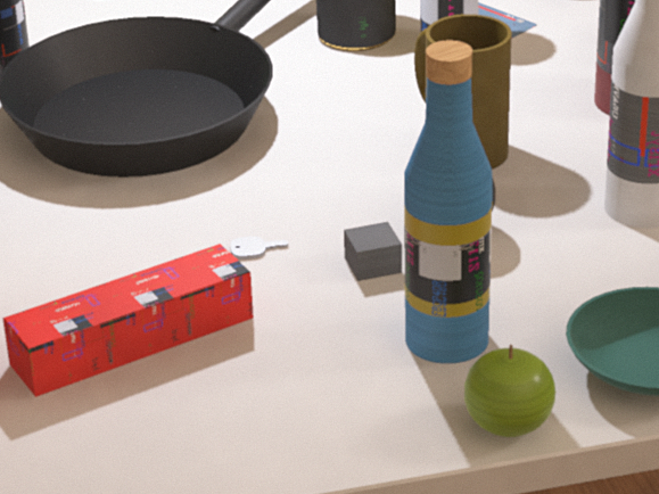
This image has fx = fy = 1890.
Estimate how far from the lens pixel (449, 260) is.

About 1.29 meters.

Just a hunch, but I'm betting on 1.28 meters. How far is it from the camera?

About 1.29 meters.

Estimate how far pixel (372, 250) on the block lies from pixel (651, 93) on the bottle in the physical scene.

About 0.24 meters.

